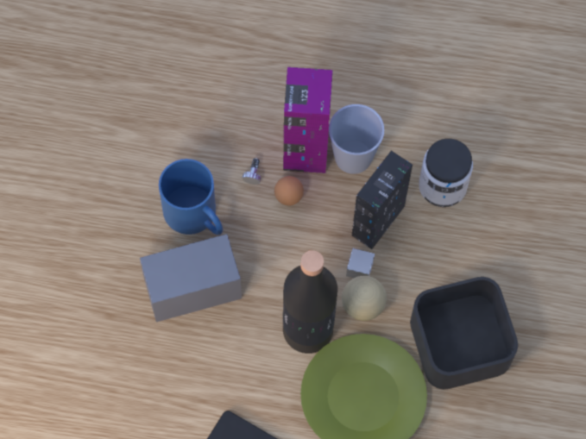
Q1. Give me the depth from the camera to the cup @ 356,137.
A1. 8.7 ft.

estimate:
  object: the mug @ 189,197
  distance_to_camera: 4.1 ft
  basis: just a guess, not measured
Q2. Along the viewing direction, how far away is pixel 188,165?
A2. 8.4 ft.

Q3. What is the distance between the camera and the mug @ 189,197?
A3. 8.6 ft.

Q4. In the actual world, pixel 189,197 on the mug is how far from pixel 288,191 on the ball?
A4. 0.5 ft.

